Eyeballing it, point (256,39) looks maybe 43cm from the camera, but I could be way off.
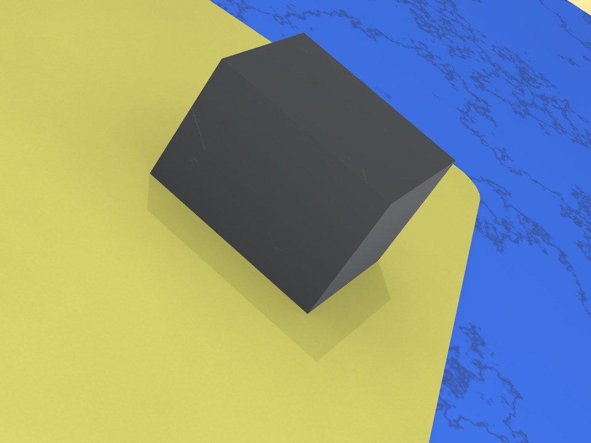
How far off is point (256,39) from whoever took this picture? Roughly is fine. about 44cm
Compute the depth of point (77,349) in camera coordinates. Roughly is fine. about 27cm
